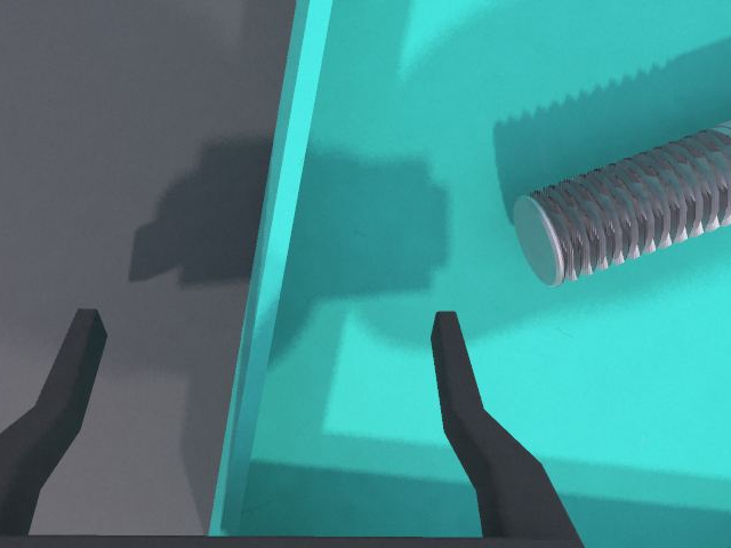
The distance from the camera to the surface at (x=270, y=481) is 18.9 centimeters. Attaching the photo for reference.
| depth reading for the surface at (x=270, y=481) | 18.9 centimeters |
